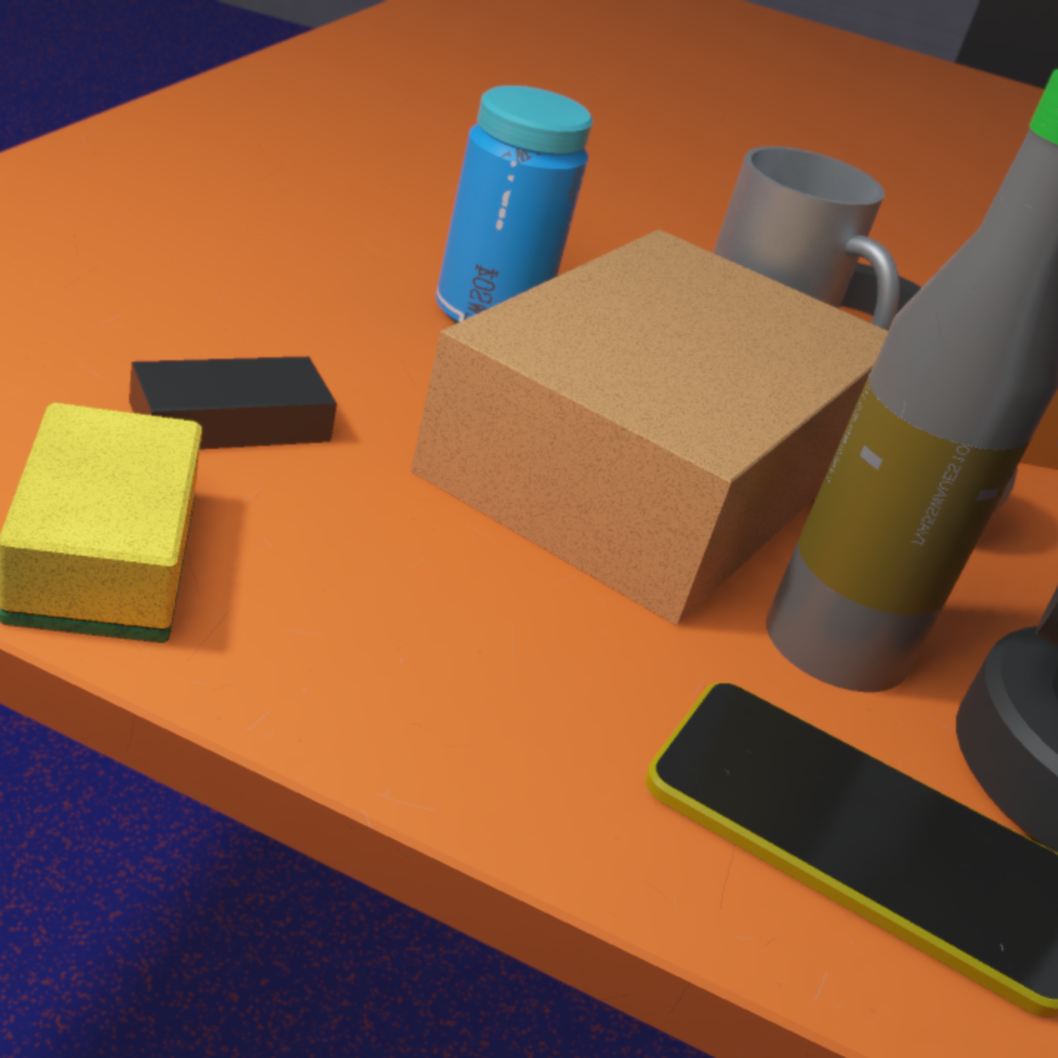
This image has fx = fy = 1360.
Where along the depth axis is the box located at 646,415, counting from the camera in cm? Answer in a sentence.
I'd estimate 53.2 cm.
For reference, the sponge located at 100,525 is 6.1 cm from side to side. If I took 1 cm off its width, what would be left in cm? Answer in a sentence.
That comes to 5.1 cm.
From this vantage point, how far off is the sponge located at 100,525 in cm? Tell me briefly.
46.6 cm.
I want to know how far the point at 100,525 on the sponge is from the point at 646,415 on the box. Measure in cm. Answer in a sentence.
It comes to 21.3 cm.
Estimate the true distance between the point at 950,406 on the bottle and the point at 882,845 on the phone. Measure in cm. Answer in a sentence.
I get 14.9 cm.
